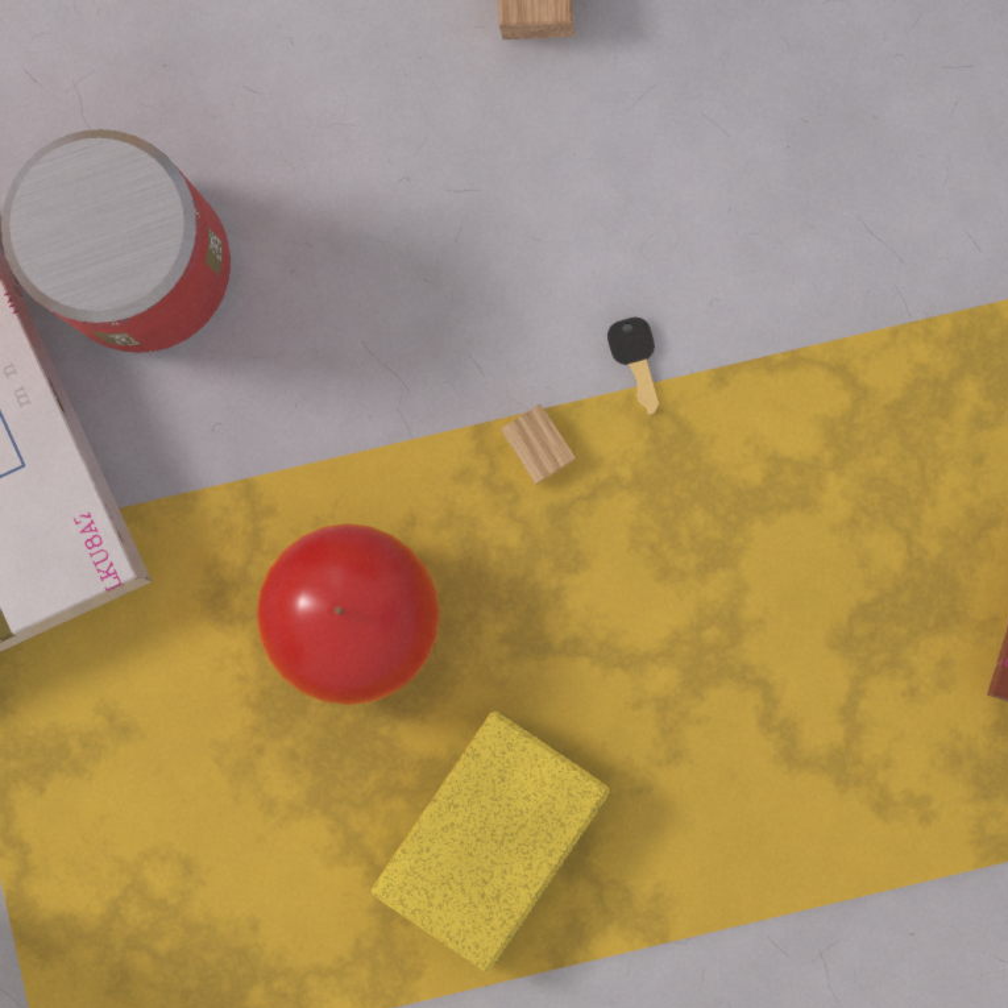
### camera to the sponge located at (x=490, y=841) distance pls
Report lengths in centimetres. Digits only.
137

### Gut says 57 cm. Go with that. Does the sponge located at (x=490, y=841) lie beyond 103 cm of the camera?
Yes

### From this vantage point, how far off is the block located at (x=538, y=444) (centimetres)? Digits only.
140

